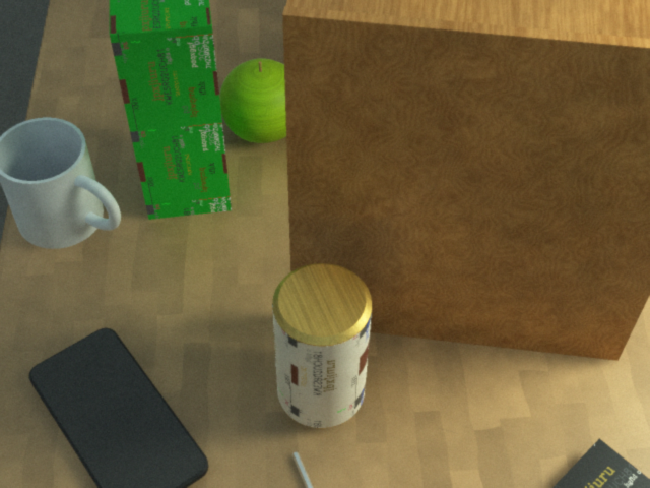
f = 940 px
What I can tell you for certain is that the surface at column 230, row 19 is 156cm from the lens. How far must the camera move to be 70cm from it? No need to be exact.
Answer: 86cm
